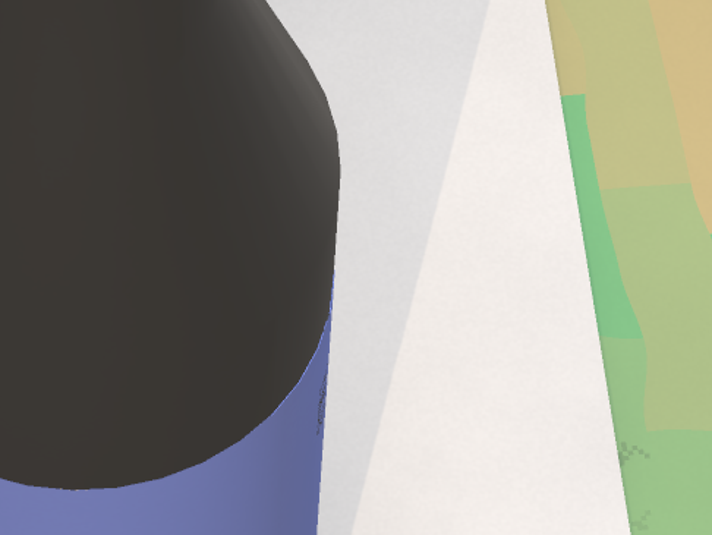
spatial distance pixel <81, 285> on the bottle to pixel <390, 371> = 0.176 m.
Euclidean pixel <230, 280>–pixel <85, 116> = 0.032 m.
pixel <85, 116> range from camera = 0.489 m.
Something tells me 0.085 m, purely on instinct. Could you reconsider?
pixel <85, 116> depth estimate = 0.489 m.
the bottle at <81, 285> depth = 0.503 m.
